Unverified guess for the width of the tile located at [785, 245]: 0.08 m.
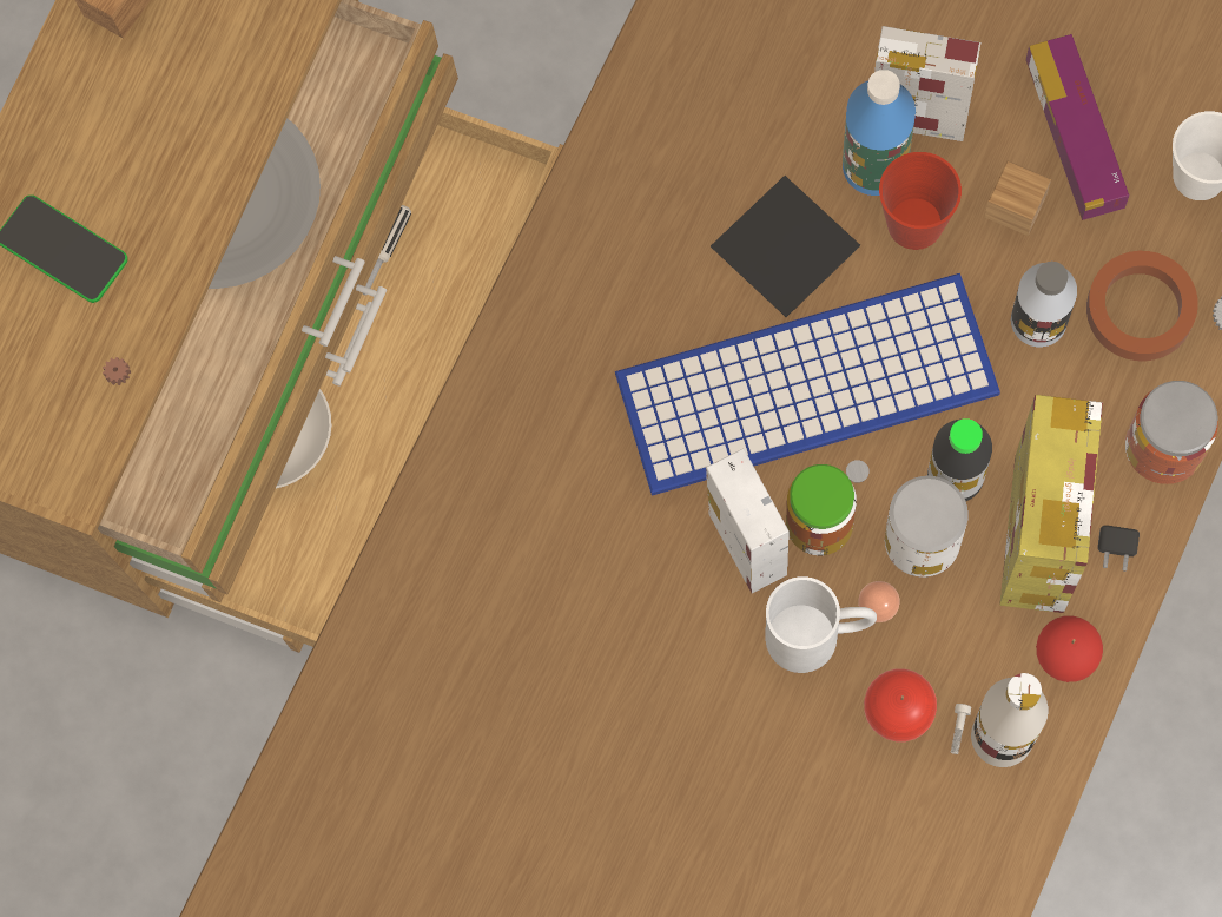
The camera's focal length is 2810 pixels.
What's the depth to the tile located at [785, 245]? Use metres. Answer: 2.82 m
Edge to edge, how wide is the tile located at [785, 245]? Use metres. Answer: 0.1 m
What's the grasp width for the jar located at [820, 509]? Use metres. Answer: 0.06 m
